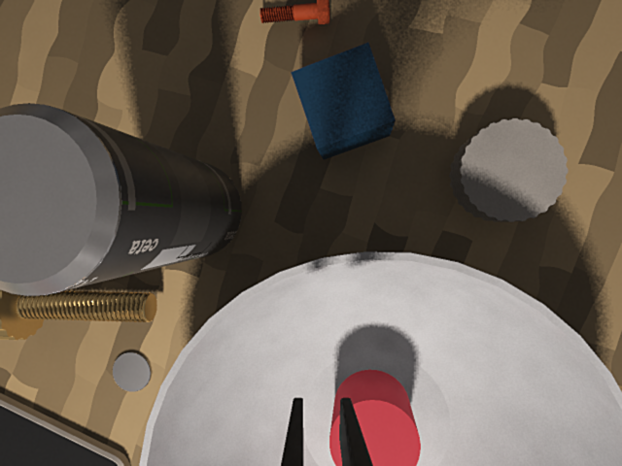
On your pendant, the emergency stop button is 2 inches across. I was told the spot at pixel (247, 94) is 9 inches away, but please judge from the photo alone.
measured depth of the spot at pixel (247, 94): 10 inches.
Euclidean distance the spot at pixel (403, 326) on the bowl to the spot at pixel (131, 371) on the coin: 6 inches.
